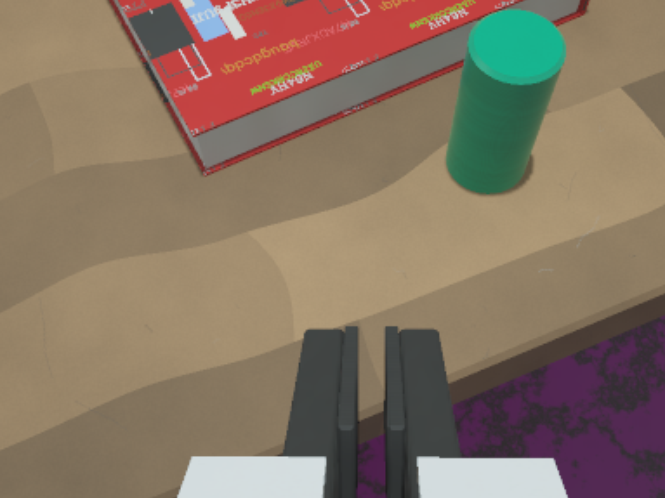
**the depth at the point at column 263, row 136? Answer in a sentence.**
It's about 252 millimetres away.

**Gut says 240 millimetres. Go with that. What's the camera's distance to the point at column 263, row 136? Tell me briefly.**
Estimated at 252 millimetres.

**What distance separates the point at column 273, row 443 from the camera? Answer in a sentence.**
I'd estimate 208 millimetres.

